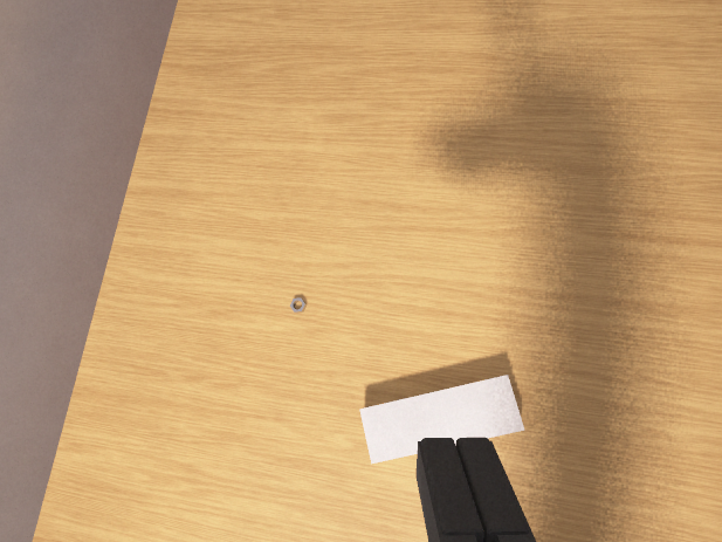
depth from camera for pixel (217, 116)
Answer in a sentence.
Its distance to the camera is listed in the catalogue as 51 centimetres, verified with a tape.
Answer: Seen from the camera, pixel (217, 116) lies at a depth of 51 centimetres.
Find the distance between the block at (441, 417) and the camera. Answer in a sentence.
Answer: Relative to the camera, the block at (441, 417) sits at a depth of 37.7 centimetres.
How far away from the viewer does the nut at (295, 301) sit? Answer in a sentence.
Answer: The nut at (295, 301) is at a depth of 44.2 centimetres.
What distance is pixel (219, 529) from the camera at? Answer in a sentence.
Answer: Pixel (219, 529) sits 41.1 centimetres from the camera.
